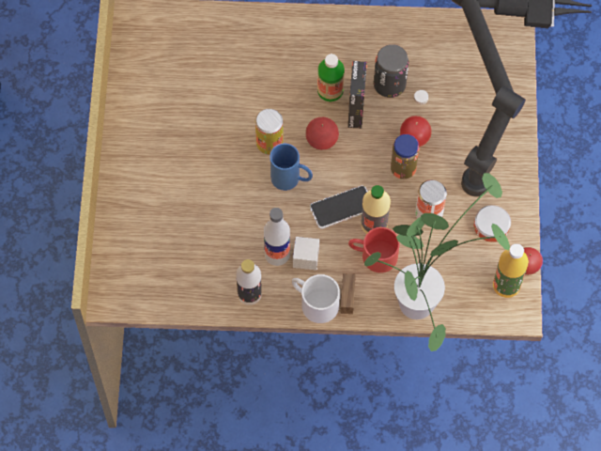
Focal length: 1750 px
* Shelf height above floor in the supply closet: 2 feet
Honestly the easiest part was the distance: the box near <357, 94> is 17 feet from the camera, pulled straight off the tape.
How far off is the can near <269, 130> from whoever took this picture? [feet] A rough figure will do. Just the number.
17

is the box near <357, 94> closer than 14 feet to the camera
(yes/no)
No.

